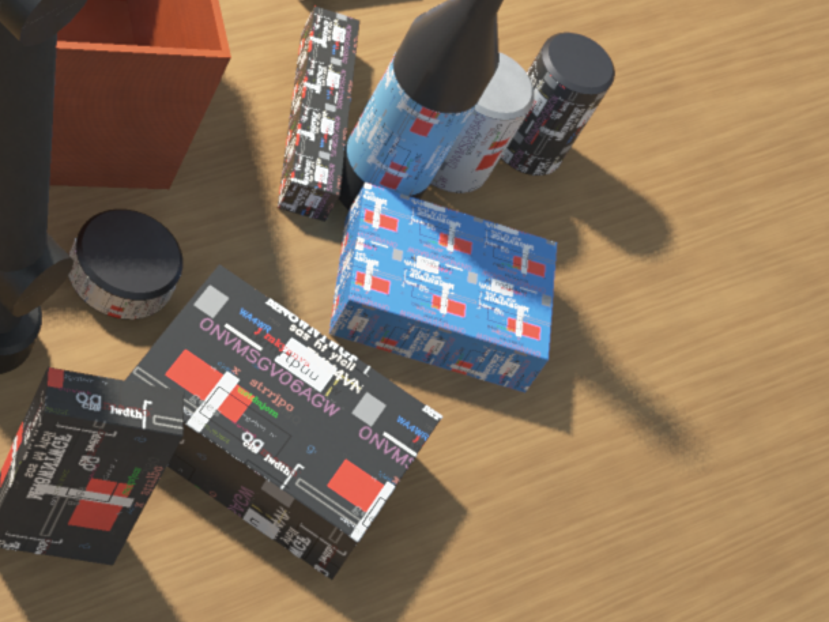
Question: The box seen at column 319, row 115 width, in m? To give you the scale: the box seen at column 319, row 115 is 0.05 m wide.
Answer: In reality, the box seen at column 319, row 115 is 0.05 m wide.

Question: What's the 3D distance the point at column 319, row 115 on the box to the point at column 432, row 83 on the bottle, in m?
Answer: The vector from the point at column 319, row 115 on the box to the point at column 432, row 83 on the bottle has a length of 0.17 m.

